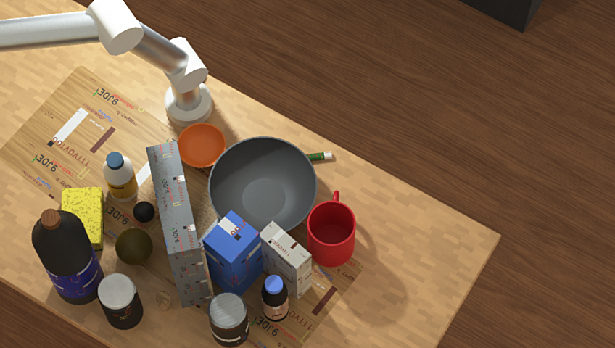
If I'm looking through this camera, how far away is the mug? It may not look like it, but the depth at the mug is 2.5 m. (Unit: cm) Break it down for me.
Depth ≈ 250.0 cm (given)
No estimate is needed, so the answer is 250.0 cm.
